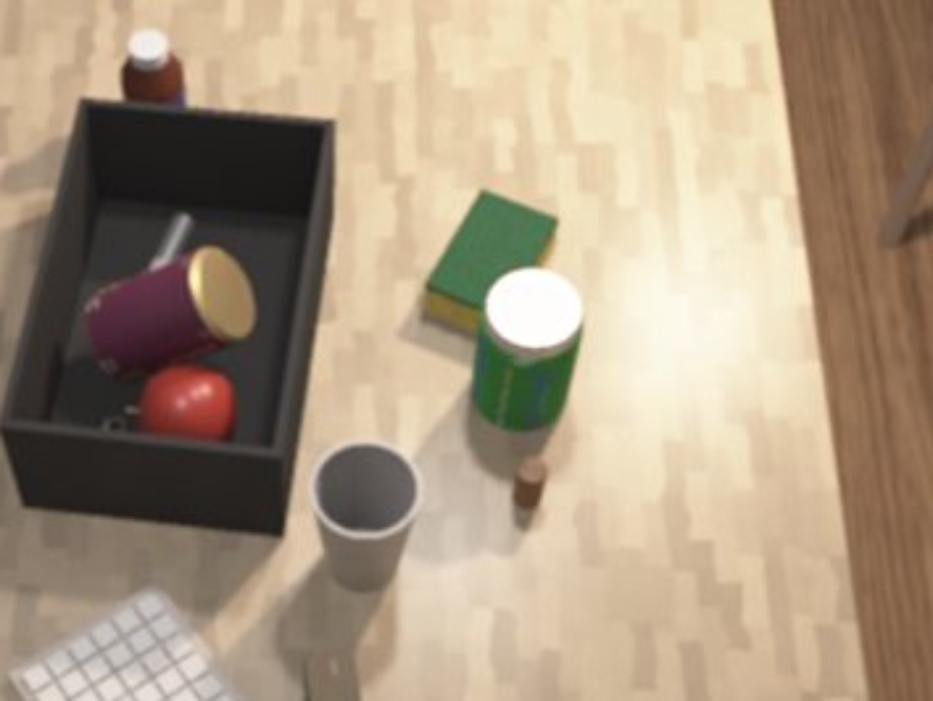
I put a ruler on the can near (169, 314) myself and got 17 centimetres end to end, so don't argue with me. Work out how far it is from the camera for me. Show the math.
Physical size = 17.0 cm (given)
Endpoints: (91, 349), (246, 284)
Size in the image = sqrt((246 - 91)**2 + (349 - 284)**2) = 168 px
Focal length ~ 1780 px
Depth = focal length * physical size / size in the image = 1780 * 17.0 / 168 = 180.1 cm
